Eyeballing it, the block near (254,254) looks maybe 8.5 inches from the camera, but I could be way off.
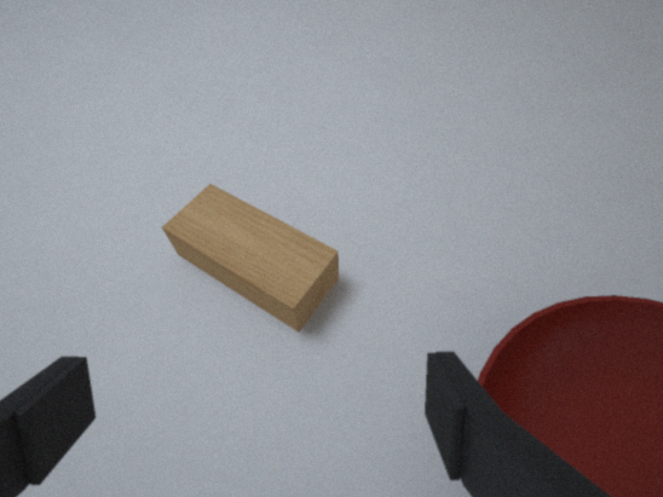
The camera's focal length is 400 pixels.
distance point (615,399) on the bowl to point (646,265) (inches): 4.1
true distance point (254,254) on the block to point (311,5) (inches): 16
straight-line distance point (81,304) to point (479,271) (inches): 10.7
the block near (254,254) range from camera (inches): 9.9
